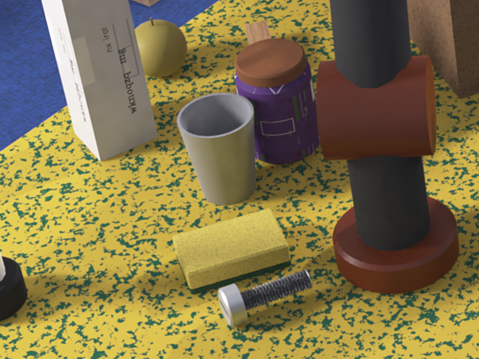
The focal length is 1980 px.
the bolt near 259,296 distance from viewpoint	1.85 metres.
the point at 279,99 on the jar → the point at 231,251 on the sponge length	0.18 metres.
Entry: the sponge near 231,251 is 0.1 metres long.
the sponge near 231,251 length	0.1 metres.
